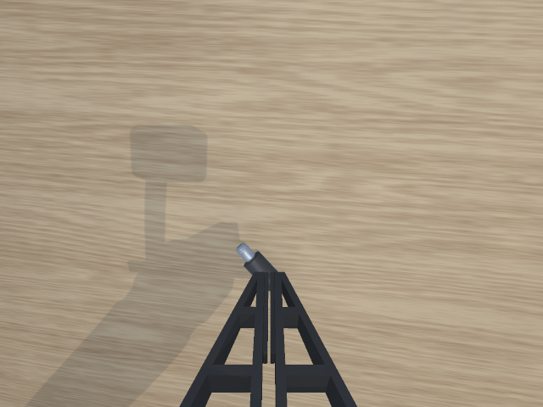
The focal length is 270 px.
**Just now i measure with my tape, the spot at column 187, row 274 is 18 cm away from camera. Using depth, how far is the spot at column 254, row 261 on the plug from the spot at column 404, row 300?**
9.7 cm

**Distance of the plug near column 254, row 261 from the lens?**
15.8 cm

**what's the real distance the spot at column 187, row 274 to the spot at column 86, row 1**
16.4 cm

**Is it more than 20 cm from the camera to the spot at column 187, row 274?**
nope

